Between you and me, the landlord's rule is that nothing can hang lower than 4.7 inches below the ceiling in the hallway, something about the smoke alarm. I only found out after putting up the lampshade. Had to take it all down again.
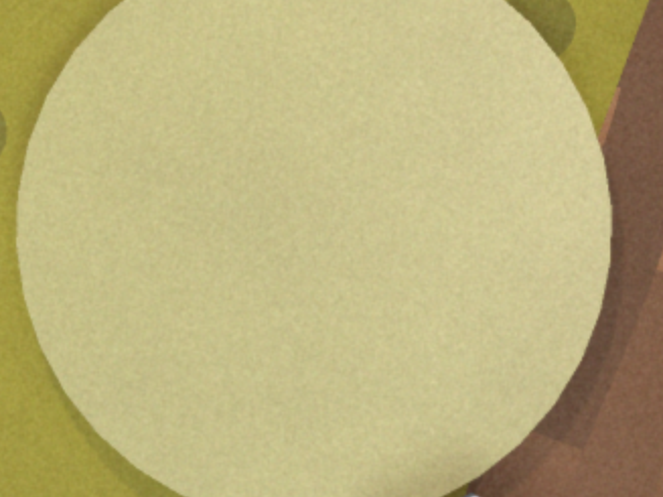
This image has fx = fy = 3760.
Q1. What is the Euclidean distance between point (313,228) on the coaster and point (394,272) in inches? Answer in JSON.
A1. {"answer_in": 0.6}

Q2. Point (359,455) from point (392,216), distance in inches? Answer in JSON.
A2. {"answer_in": 1.6}

